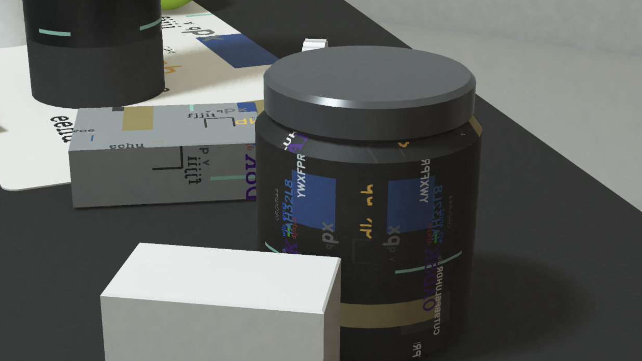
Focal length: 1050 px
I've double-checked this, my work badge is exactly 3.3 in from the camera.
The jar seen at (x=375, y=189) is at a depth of 13.9 in.
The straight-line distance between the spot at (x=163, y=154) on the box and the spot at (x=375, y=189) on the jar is 7.4 in.
